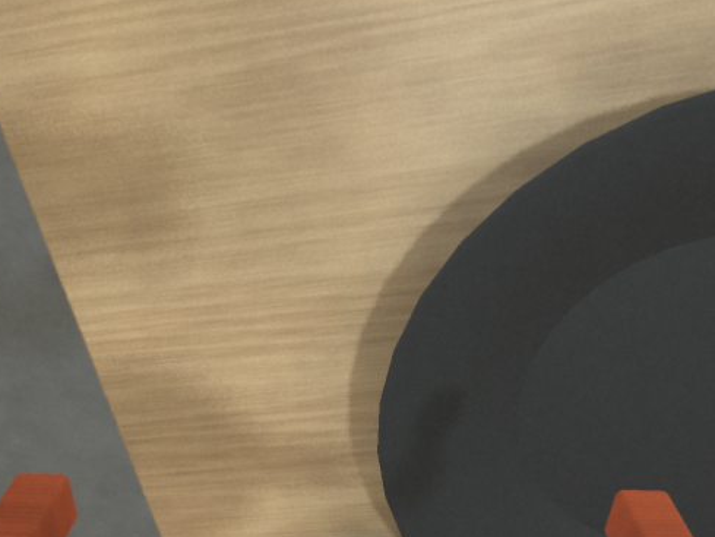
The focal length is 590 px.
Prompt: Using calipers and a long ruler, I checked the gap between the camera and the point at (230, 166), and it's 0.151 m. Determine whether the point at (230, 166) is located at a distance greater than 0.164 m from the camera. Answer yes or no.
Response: No.

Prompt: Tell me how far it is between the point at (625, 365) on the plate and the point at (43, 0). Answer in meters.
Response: 0.175 m.

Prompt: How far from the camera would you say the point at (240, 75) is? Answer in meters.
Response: 0.141 m.

